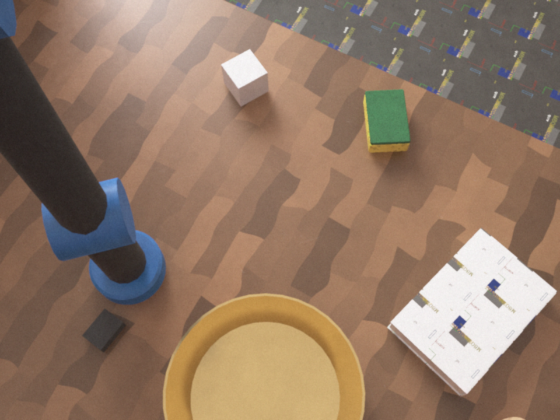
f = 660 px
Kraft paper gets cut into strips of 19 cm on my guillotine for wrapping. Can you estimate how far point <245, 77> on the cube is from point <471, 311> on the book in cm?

approximately 44.5 centimetres

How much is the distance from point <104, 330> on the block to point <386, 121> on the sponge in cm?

approximately 47.7 centimetres

